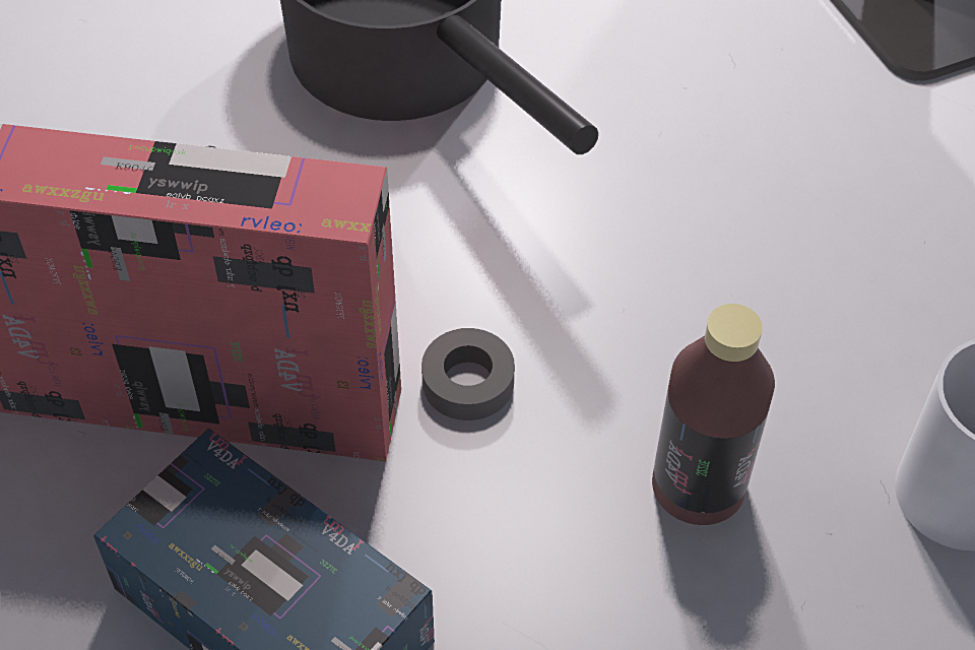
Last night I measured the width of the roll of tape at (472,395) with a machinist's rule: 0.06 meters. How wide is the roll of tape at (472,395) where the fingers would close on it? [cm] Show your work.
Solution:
True size ≈ 6.0 cm (given)
So the width is 6.0 cm.
